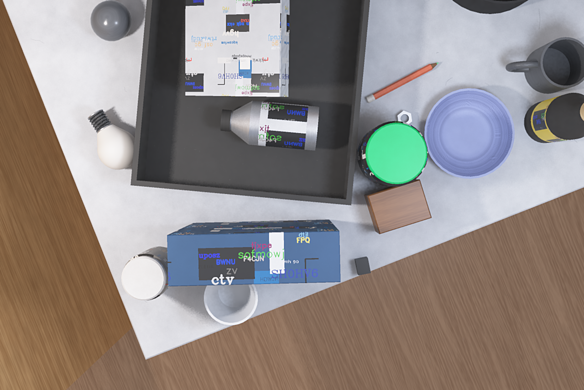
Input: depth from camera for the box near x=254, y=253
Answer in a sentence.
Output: Along the camera's viewing axis, the box near x=254, y=253 is 106.5 centimetres out.
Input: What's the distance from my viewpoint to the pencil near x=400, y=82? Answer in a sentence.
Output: Relative to the camera, the pencil near x=400, y=82 sits at a depth of 134.2 centimetres.
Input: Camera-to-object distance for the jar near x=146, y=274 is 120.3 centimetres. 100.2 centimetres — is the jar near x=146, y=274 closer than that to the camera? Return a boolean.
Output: false
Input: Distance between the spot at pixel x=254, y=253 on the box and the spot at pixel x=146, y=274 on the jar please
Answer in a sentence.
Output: As the crow flies, the spot at pixel x=254, y=253 on the box to the spot at pixel x=146, y=274 on the jar is 20.2 centimetres.
